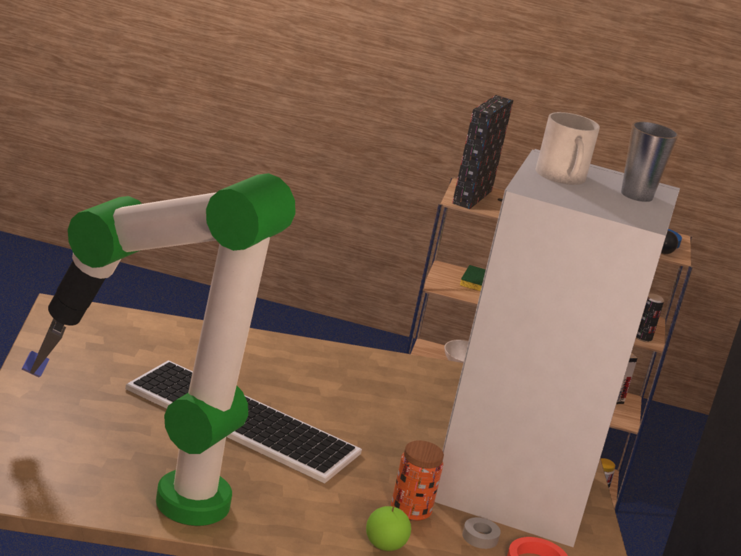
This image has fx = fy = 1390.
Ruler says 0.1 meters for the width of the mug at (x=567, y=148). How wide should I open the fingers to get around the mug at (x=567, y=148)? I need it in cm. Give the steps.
True span ~ 10.0 cm (from the question)
No estimate is needed, so the answer is 10.0 cm.
